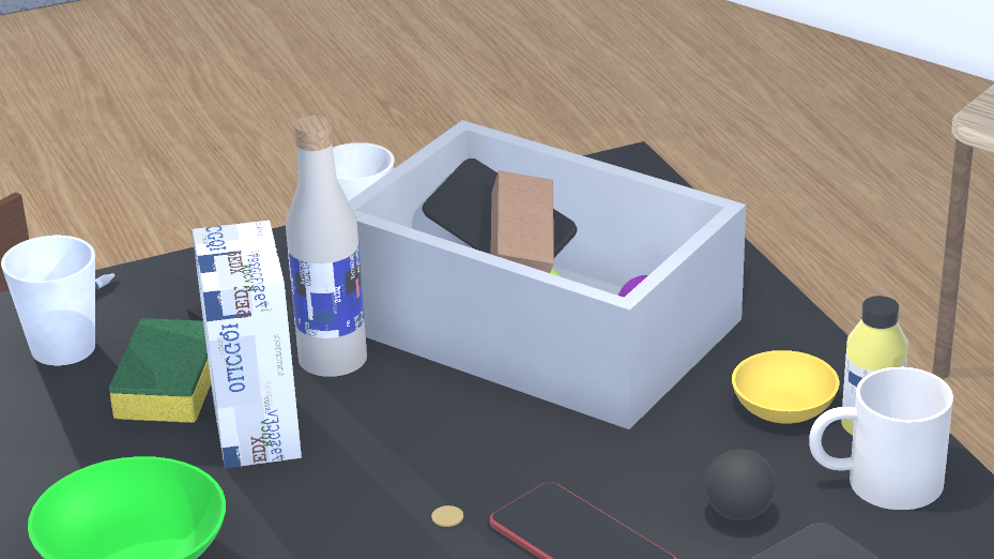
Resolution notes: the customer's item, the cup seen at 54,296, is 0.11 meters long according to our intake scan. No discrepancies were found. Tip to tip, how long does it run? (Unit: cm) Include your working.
Real size = 11.0 cm (your figure)
Answer: 11.0 cm
